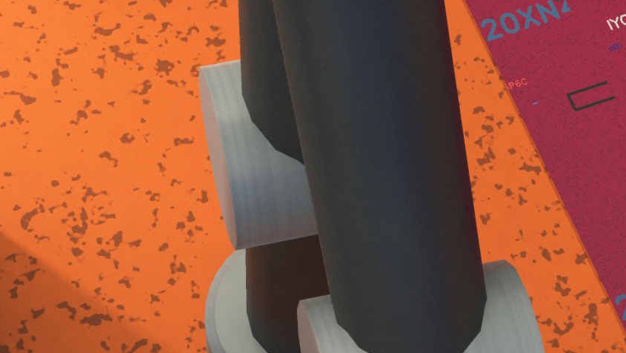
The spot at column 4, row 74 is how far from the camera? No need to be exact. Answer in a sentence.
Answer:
Seen from the camera, the spot at column 4, row 74 lies at a depth of 34 in.
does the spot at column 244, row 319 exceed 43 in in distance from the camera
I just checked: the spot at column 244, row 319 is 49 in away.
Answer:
Yep
